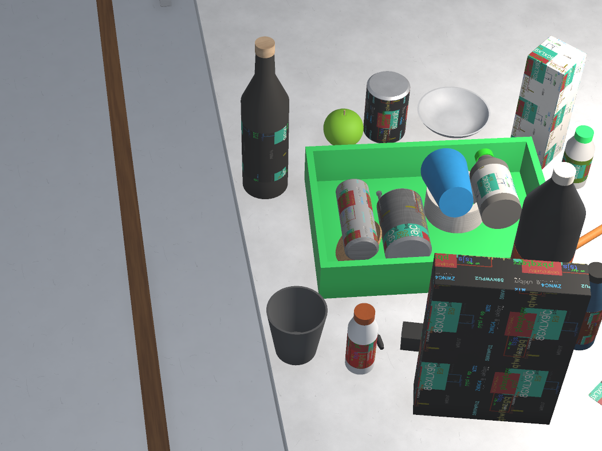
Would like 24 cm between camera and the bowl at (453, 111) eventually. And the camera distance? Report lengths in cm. 212
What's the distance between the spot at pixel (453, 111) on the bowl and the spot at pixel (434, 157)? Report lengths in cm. 26
